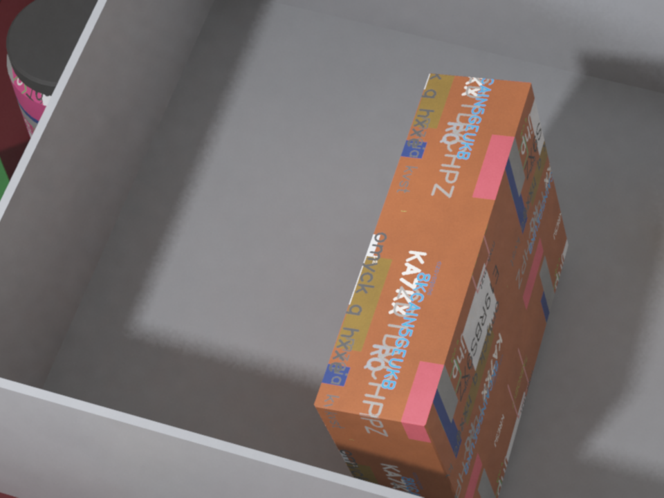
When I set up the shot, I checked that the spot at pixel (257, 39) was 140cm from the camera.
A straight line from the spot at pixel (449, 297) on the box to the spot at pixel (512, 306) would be 12.2cm long.
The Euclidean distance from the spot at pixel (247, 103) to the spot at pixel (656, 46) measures 34.3cm.
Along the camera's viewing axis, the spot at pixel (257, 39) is 140cm out.
